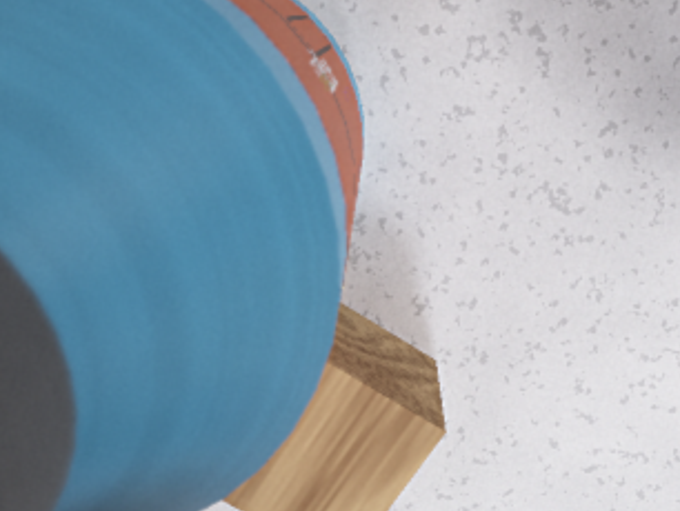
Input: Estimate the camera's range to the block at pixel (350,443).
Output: approximately 149 mm
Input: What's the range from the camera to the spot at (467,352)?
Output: approximately 179 mm
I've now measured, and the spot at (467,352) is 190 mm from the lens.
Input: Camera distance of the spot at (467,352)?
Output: 190 mm
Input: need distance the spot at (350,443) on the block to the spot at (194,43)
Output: approximately 100 mm
